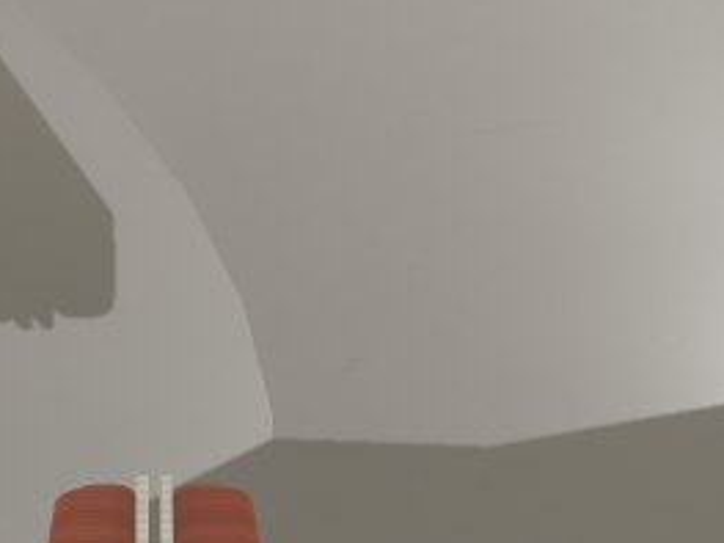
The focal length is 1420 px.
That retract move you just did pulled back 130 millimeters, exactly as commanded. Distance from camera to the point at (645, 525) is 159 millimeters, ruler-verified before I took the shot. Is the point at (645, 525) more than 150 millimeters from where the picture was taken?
yes
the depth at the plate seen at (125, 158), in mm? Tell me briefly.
The distance from the camera to the plate seen at (125, 158) is 135 millimeters.
